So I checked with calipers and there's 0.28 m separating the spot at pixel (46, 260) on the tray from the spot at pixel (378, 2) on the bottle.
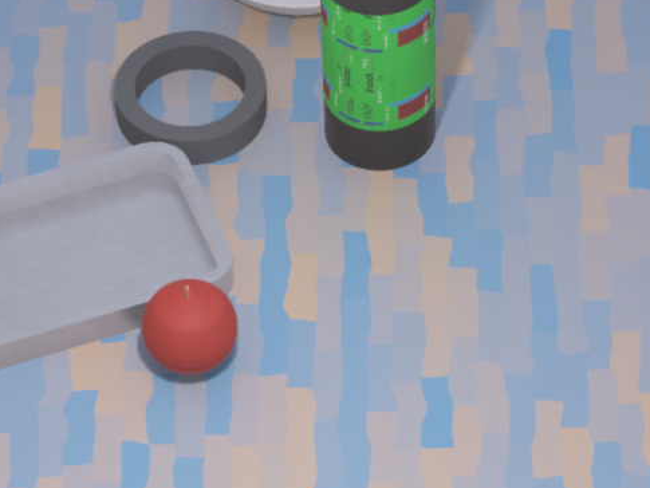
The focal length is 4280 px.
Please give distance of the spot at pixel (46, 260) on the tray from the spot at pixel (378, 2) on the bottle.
0.28 m
